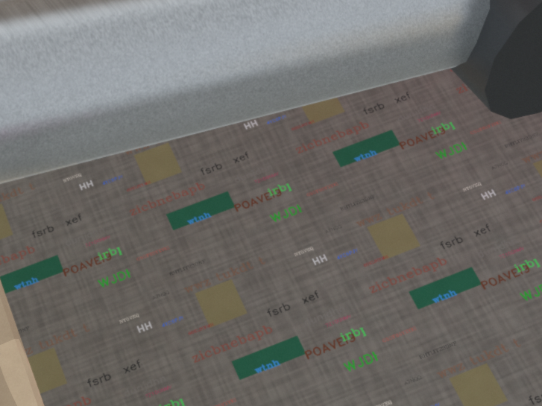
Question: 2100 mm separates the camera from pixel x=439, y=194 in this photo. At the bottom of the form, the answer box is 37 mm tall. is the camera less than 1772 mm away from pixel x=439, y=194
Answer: nope

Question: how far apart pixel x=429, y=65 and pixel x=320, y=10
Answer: approx. 60 mm

